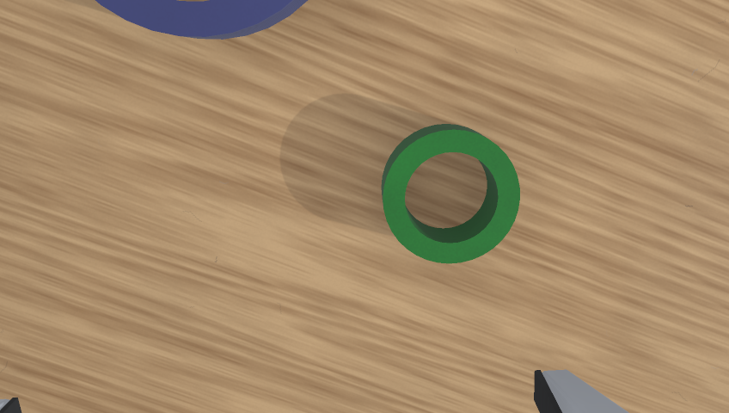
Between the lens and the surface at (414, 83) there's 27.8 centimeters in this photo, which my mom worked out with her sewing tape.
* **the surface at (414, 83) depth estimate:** 27.8 centimeters.
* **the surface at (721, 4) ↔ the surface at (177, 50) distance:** 24.7 centimeters.
